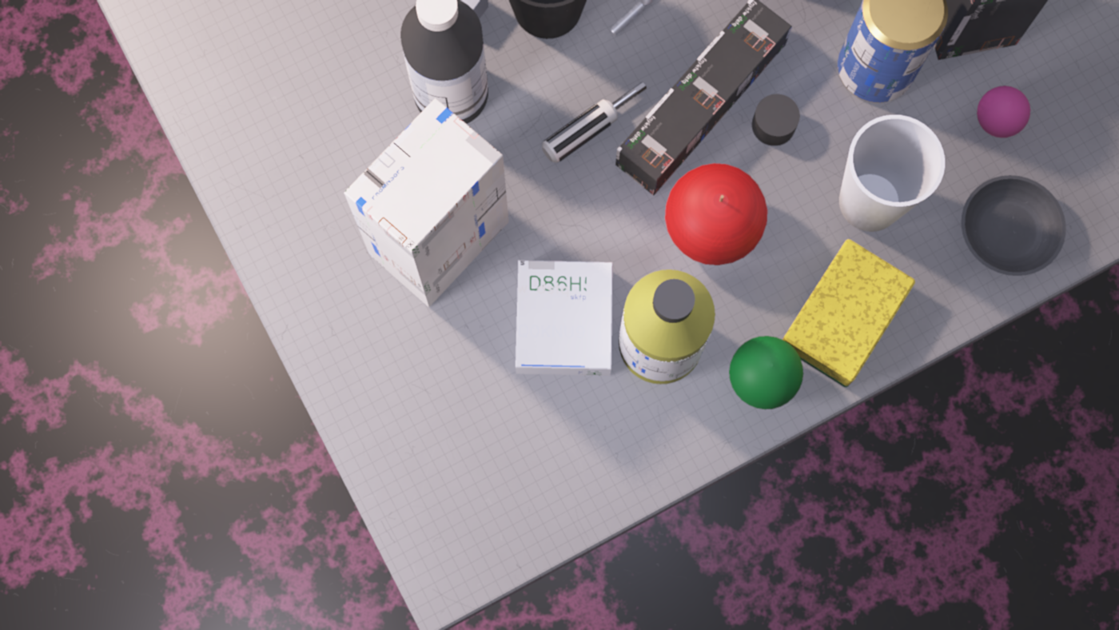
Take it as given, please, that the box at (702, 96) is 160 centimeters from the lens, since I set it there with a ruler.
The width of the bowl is 10 centimeters.
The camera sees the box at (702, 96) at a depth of 160 centimeters.
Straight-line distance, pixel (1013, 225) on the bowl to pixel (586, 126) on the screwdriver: 44 centimeters.
